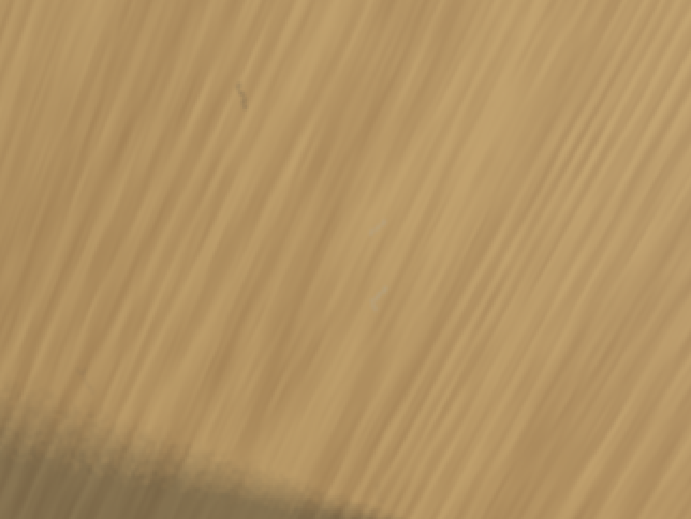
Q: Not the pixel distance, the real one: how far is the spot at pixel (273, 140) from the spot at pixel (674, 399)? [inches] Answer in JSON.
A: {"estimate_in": 2.6}
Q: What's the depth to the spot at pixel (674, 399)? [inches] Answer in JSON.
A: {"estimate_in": 4.7}
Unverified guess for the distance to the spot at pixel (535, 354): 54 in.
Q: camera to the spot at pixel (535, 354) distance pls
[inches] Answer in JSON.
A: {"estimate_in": 4.7}
